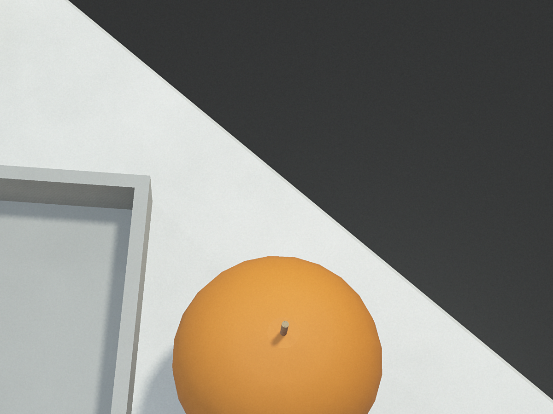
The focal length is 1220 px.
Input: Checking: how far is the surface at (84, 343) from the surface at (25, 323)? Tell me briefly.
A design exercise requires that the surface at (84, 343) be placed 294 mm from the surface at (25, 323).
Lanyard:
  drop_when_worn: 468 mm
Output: It comes to 26 mm.
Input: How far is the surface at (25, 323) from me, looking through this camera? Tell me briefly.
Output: Roughly 507 mm from the viewpoint.
